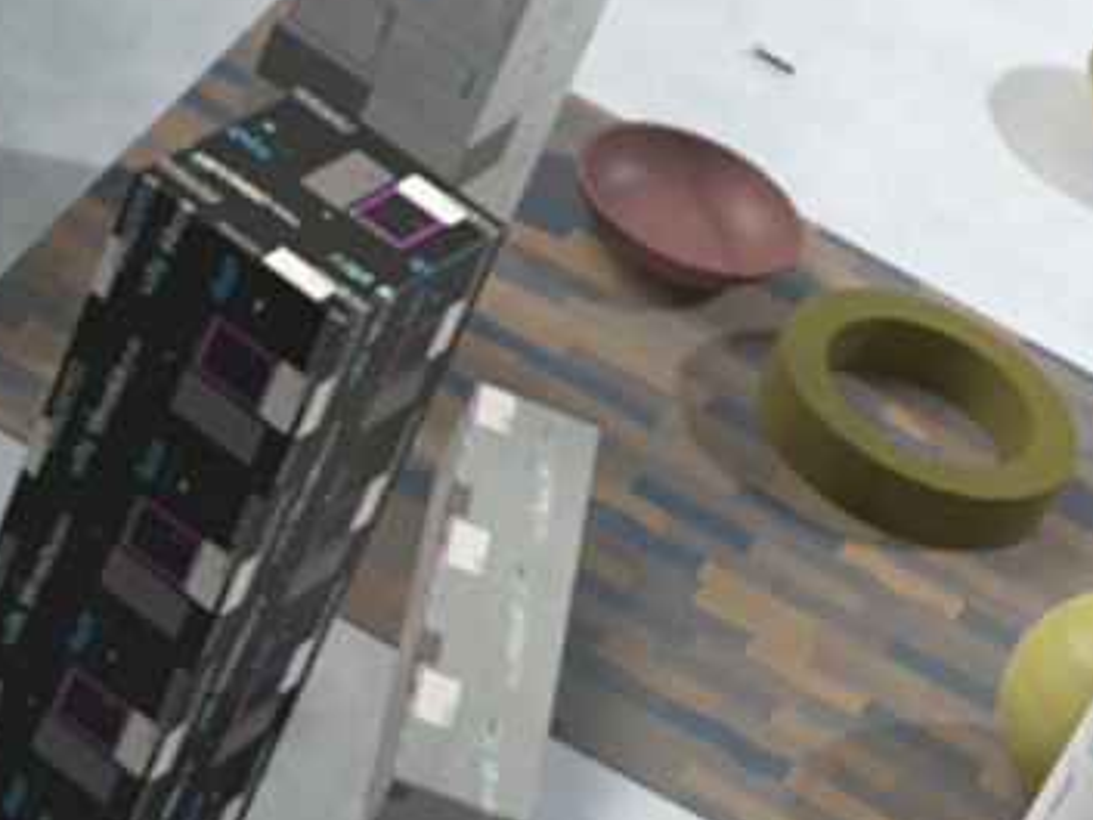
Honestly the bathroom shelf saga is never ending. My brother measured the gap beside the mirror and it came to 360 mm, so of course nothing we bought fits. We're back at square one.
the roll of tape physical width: 104 mm.
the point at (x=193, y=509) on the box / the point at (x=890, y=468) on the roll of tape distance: 402 mm.
